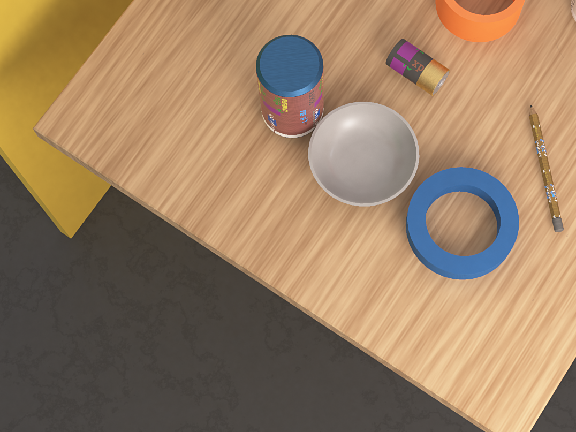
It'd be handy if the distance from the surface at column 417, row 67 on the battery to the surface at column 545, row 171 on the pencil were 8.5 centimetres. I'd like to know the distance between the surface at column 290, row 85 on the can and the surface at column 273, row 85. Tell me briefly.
Straight line: 1.7 centimetres.

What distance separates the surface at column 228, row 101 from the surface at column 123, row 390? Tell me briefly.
It's about 68.5 centimetres.

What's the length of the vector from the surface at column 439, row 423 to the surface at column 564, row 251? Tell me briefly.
Approximately 62.9 centimetres.

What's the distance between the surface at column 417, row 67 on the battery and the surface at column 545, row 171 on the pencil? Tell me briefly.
17.2 centimetres or so.

